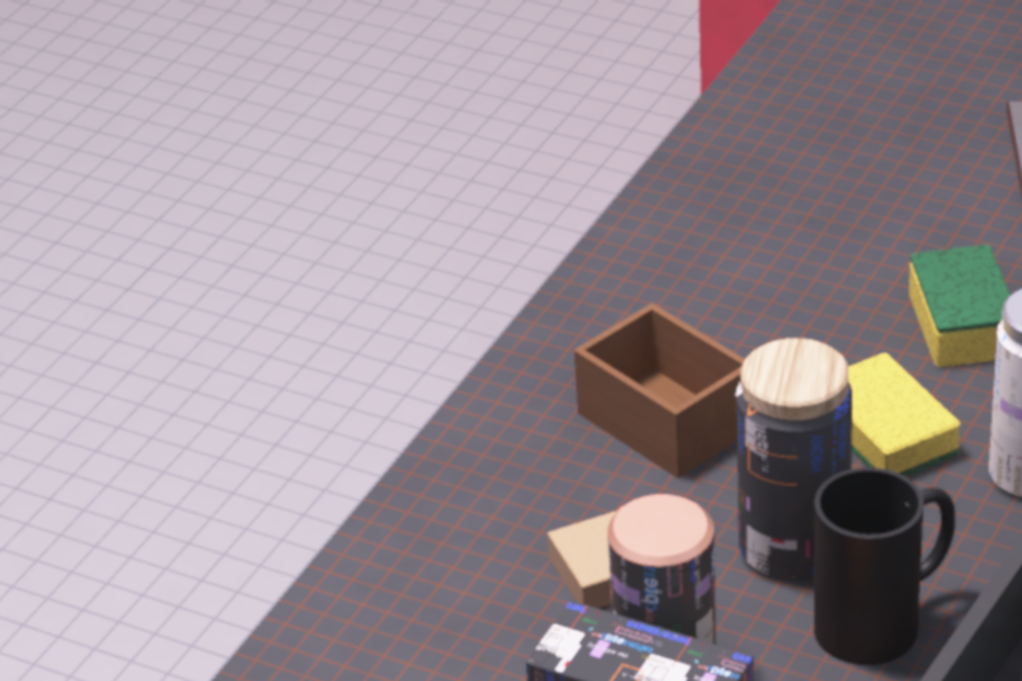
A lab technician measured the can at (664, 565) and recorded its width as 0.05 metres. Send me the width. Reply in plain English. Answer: 0.05 metres wide.
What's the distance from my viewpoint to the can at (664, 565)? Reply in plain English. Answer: The depth is 1.36 metres.
